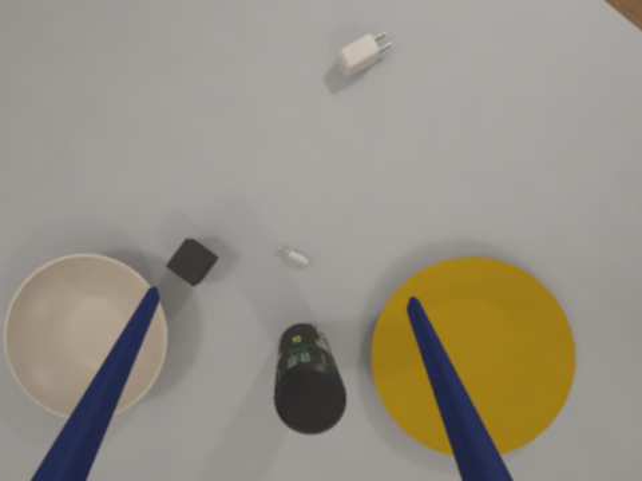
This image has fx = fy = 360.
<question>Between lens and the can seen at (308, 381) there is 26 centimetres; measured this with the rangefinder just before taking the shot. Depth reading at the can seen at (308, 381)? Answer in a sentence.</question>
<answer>The can seen at (308, 381) sits 26 centimetres from the camera.</answer>
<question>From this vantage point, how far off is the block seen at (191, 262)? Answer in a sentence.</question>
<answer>The block seen at (191, 262) is at a depth of 34.9 centimetres.</answer>
